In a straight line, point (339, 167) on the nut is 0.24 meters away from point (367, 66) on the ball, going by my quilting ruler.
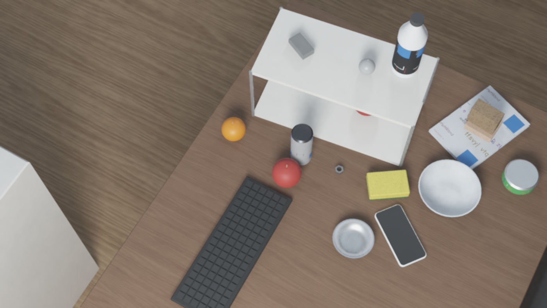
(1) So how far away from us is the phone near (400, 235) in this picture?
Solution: 1.59 meters
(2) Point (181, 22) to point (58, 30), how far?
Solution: 0.41 meters
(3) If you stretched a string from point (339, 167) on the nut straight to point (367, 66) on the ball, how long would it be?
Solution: 0.24 meters
